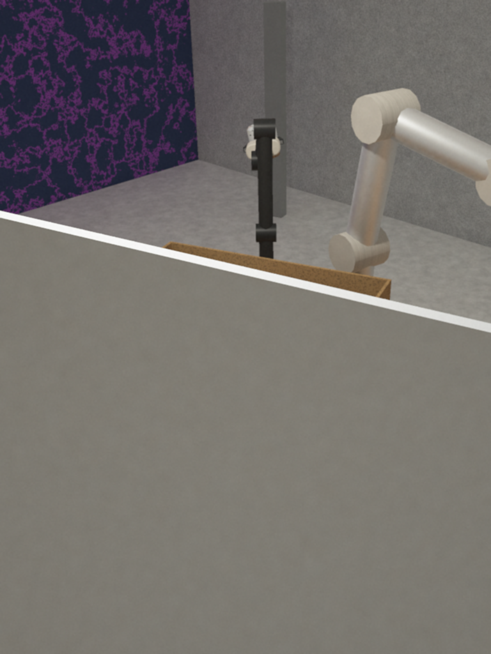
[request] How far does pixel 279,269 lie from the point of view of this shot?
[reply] 1.9m
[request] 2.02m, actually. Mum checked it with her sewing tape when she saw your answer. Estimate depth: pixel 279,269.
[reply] 2.02m
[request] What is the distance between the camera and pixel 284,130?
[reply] 5.15m
